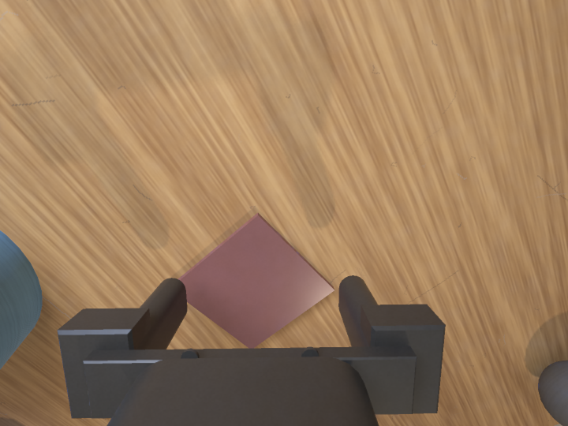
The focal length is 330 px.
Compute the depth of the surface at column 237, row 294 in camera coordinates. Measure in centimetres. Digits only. 17.7
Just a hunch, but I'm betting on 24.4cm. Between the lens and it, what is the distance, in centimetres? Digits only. 17.7
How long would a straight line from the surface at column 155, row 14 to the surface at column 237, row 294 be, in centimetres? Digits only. 13.1
